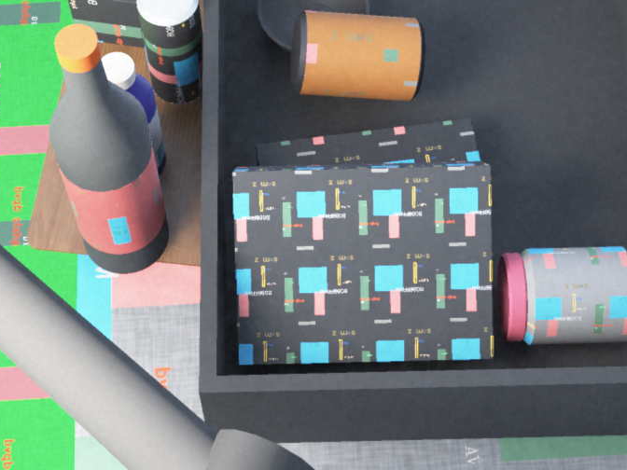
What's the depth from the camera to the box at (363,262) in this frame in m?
1.152 metres
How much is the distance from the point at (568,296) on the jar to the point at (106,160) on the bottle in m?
0.382 metres
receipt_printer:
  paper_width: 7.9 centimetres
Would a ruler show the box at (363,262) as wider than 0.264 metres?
no
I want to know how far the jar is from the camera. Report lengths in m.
1.152 metres
